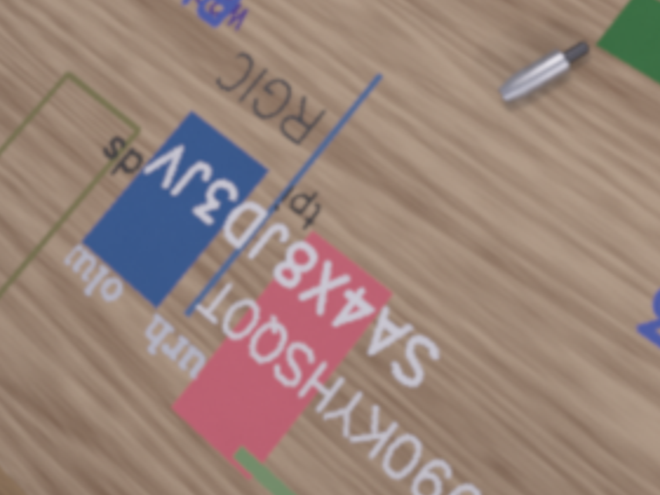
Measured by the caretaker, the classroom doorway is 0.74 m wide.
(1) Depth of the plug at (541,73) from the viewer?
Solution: 0.36 m
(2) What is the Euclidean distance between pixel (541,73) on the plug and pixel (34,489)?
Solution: 0.24 m
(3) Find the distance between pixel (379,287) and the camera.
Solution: 0.37 m
